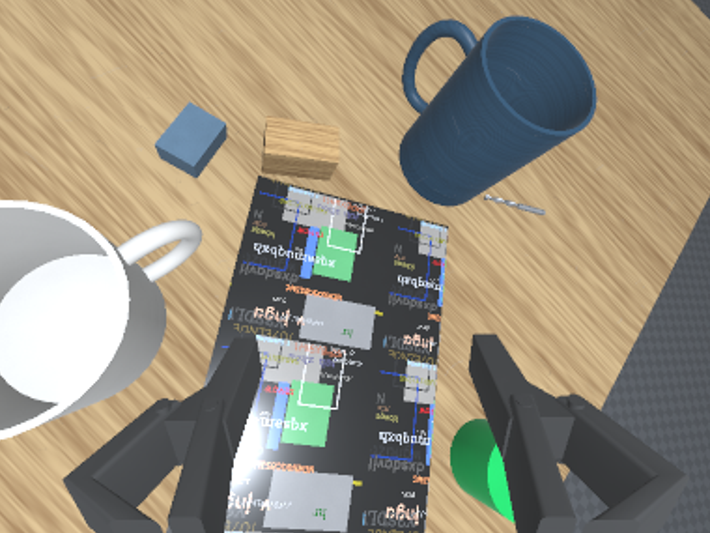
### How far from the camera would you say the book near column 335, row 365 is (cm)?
23.4

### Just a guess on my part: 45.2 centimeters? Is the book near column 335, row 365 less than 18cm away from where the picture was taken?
Nope.

